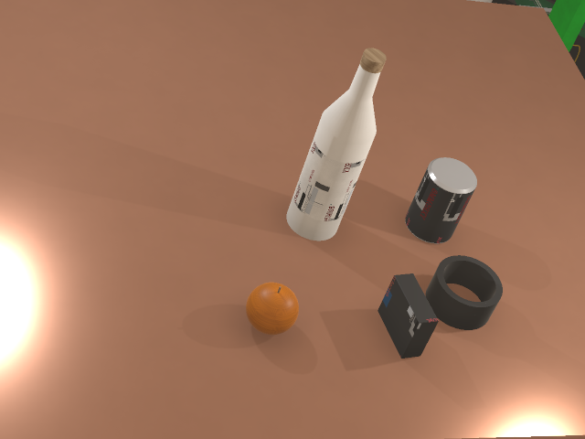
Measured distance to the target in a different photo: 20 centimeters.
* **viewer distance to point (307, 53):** 201 centimeters
